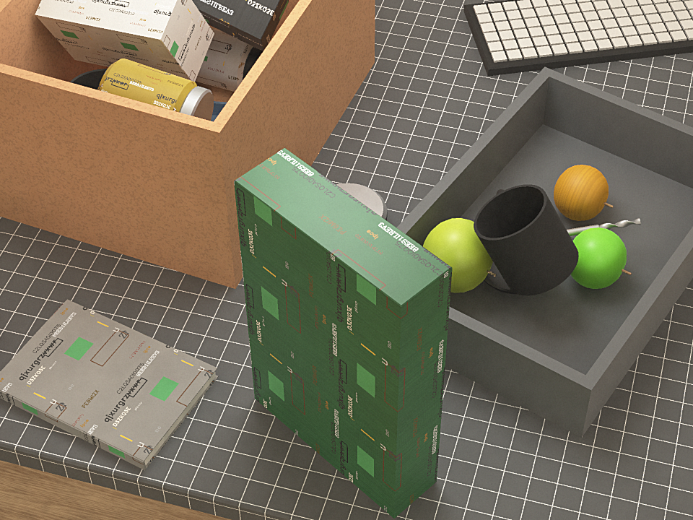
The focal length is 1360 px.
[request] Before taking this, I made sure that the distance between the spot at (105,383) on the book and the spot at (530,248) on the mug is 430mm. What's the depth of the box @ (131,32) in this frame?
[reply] 1392mm.
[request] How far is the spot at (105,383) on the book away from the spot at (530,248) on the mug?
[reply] 430mm.
